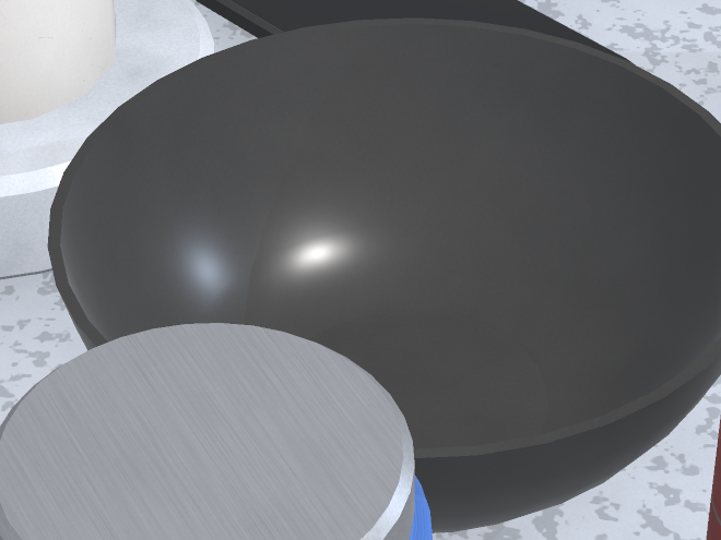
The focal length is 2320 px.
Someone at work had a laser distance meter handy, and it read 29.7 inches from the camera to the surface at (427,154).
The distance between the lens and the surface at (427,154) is 29.7 inches.
